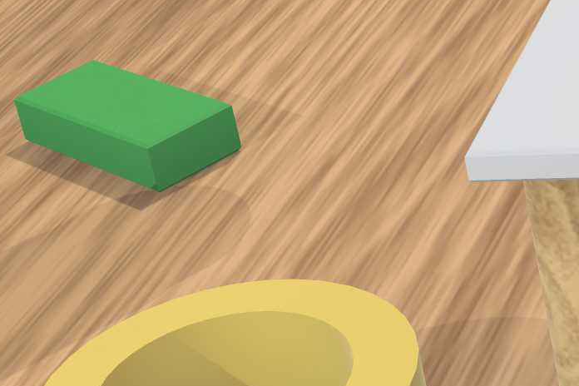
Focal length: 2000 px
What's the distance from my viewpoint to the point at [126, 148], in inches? Roughly 32 inches from the viewpoint.
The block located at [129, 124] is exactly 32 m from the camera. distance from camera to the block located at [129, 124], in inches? It looks closer to 32.3 inches, so I'd double-check that 32 m.
